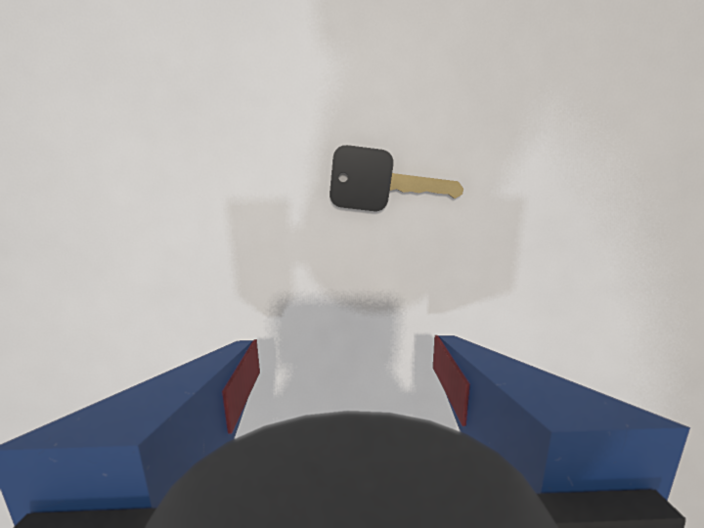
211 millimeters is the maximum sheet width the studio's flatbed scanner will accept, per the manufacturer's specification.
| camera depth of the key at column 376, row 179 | 126 millimeters |
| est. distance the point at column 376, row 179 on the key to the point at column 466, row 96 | 50 millimeters |
